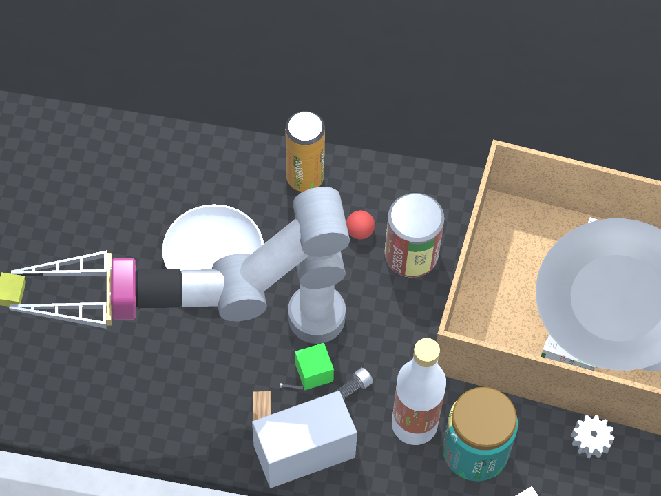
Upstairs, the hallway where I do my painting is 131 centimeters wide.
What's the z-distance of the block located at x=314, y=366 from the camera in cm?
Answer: 204
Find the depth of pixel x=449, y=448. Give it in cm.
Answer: 197
